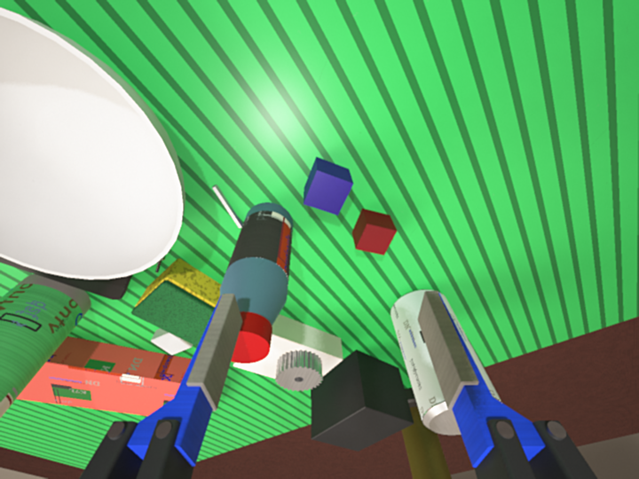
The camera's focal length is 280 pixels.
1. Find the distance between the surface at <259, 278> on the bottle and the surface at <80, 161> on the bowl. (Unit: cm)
~17.6 centimetres.
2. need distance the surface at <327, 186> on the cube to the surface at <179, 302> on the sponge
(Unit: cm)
~17.6 centimetres.
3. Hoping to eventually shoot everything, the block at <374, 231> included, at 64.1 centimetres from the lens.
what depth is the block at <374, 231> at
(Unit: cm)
~23.5 centimetres.
